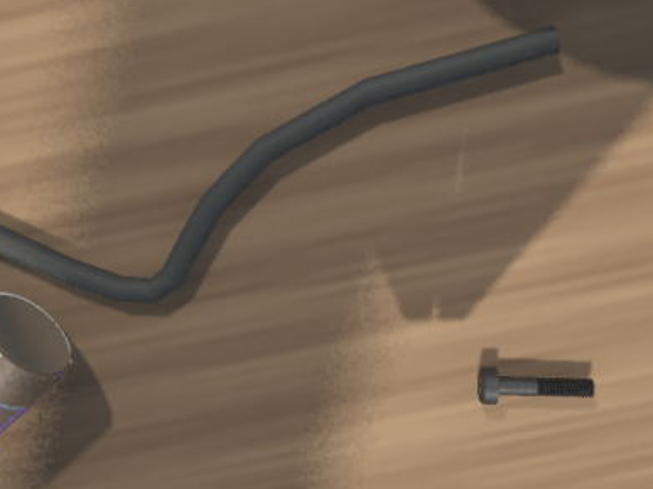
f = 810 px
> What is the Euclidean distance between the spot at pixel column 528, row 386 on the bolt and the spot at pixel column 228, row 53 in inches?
roughly 3.5 inches
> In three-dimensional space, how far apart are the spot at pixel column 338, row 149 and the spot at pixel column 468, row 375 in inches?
2.2 inches or so.
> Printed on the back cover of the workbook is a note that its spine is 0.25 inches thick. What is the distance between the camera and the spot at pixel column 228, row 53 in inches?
It's roughly 6 inches from the lens.
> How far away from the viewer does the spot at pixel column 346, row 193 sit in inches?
It's about 6.3 inches away.
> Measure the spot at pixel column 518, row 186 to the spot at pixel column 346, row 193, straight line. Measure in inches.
I get 1.3 inches.
